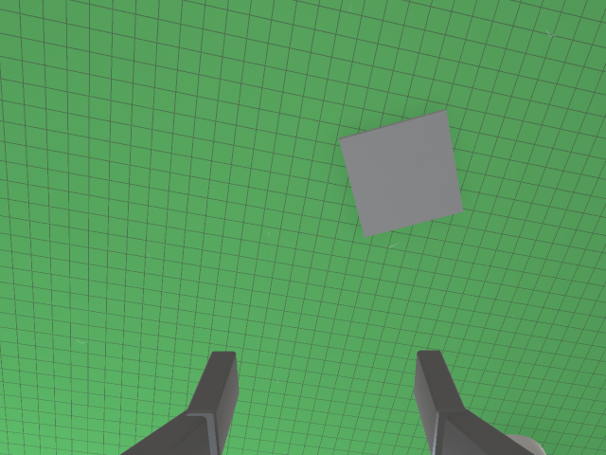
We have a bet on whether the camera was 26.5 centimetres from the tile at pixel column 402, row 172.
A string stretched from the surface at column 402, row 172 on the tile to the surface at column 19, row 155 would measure 19.8 centimetres.
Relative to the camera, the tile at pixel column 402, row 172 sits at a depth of 22.2 centimetres.
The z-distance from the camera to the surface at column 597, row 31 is 19.8 centimetres.
